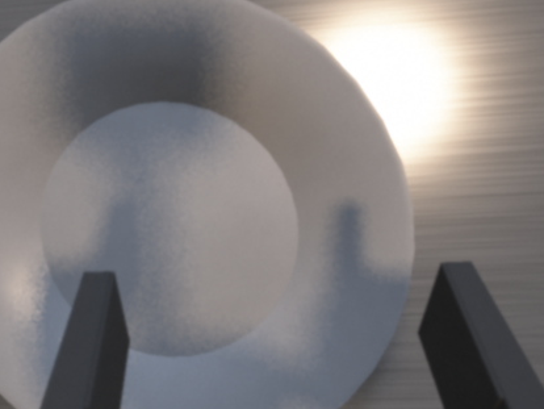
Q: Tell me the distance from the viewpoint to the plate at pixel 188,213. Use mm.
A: Close to 195 millimeters.
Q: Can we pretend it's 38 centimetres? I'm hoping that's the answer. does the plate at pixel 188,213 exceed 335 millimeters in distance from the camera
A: nope
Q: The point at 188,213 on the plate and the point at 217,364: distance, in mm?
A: Approximately 58 millimeters.
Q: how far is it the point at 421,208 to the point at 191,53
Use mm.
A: Around 97 millimeters.
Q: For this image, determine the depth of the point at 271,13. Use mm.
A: About 167 millimeters from the camera.
